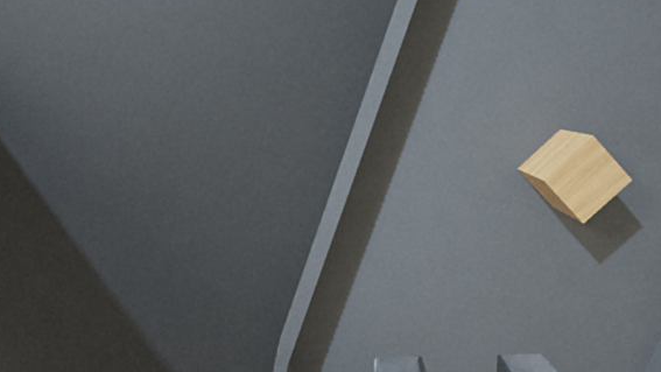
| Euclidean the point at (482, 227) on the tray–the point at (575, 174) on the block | 5.1 cm. |
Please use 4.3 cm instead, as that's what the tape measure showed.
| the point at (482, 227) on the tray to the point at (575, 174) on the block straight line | 4.3 cm. |
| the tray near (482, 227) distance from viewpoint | 19.1 cm. |
